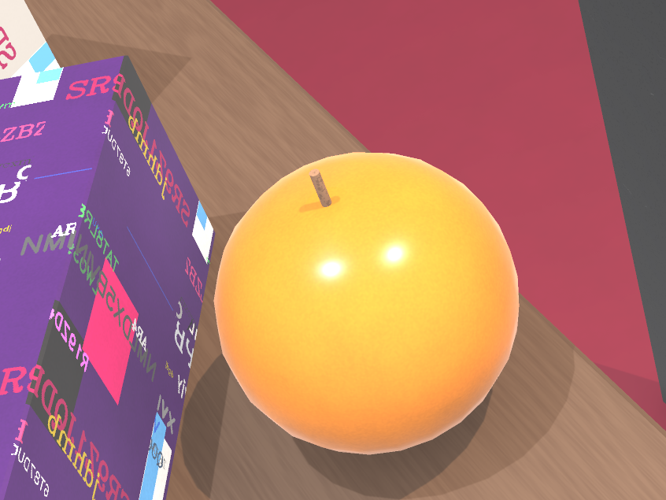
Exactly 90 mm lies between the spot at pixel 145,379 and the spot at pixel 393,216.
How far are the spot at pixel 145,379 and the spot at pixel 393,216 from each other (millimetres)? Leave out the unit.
90
